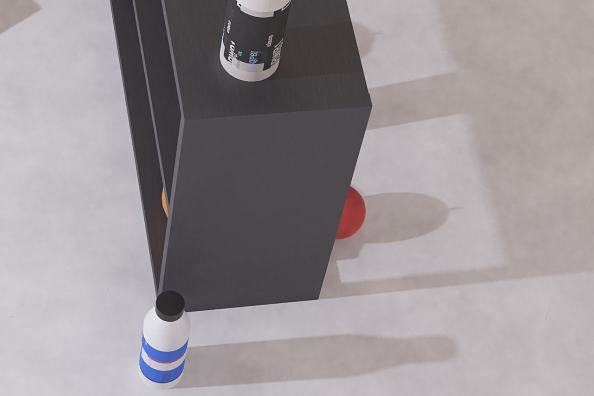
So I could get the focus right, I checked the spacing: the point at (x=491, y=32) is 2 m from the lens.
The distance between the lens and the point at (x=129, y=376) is 1.72 m.
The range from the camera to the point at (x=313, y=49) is 1.54 m.
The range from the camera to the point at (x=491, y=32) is 2 m.
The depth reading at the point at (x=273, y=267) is 1.72 m.
